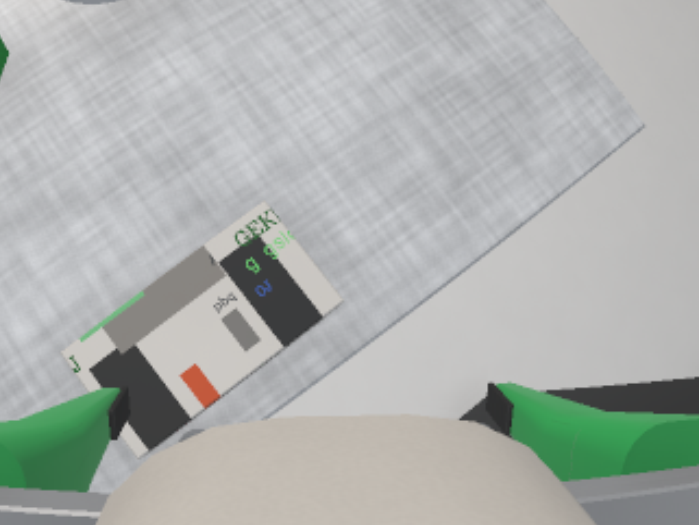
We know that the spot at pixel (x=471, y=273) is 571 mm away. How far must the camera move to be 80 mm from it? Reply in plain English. That comes to 491 mm.
